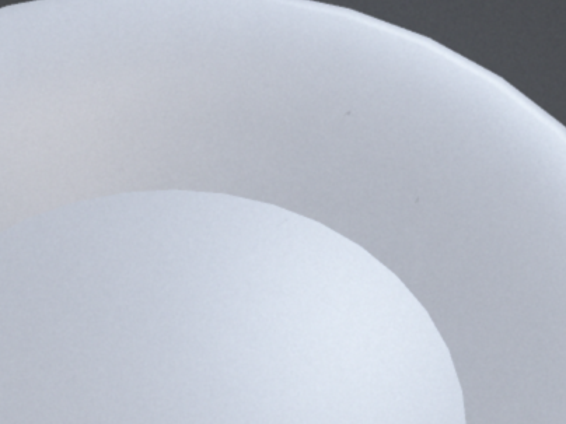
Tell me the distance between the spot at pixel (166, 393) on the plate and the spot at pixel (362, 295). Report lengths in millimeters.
Roughly 51 millimeters

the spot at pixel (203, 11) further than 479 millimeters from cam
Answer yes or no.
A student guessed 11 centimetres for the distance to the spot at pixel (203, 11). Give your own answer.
Yes

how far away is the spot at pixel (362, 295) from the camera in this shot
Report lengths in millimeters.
Roughly 831 millimeters

